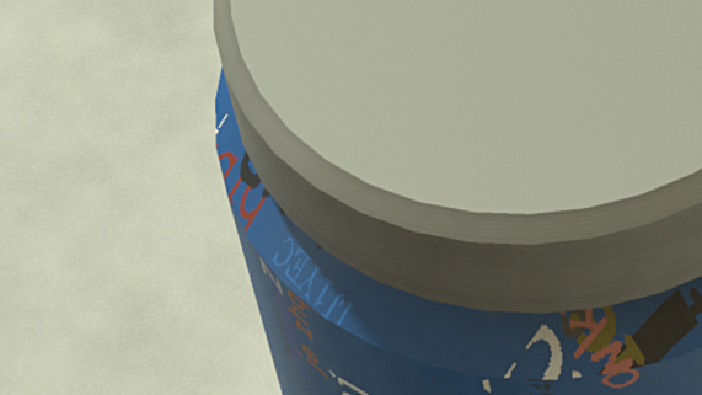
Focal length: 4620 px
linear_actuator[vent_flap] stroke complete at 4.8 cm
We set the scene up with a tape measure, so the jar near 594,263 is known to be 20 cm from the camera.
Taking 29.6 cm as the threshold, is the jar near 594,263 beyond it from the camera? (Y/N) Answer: N
